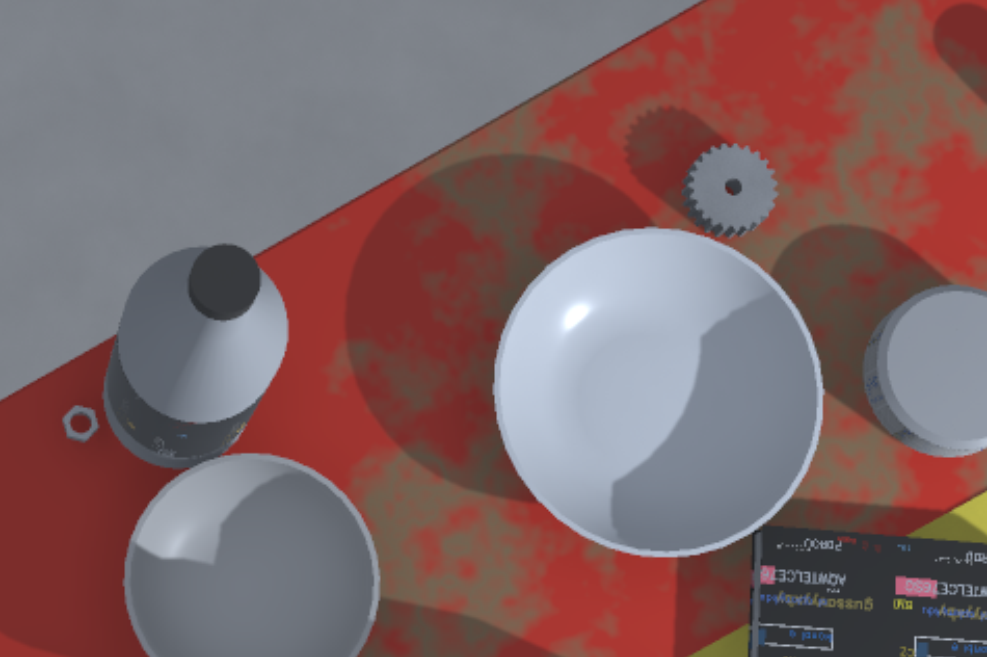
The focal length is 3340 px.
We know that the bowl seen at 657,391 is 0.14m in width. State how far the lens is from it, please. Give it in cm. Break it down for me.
Real span = 14.0 cm (given)
Edge pixels: (495, 392), (821, 392)
Apparent span = 821 - 495 = 326 px
Depth = focal length * real span / apparent span = 3340 * 14.0 / 326 = 143.4 cm
